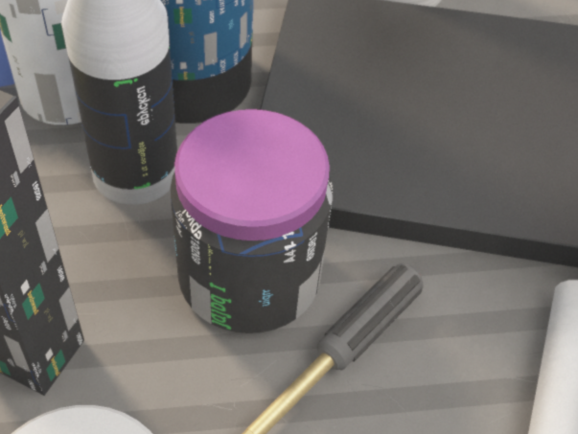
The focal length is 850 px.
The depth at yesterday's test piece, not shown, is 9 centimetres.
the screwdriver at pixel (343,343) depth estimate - 45 centimetres
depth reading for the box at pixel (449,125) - 55 centimetres
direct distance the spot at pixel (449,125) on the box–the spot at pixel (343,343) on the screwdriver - 18 centimetres
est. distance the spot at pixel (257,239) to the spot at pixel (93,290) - 13 centimetres
